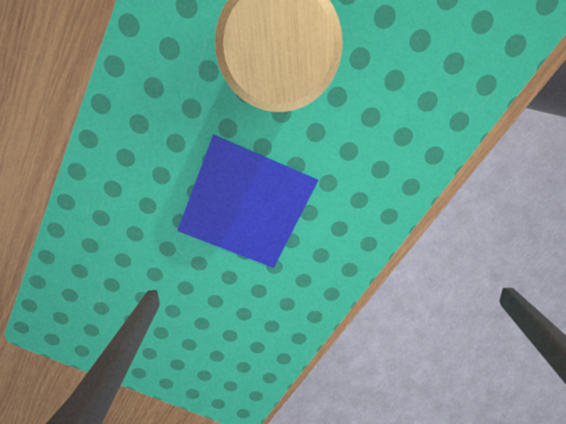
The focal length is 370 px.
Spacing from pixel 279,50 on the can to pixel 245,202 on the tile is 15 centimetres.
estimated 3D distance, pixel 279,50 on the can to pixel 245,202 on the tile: 15 centimetres.
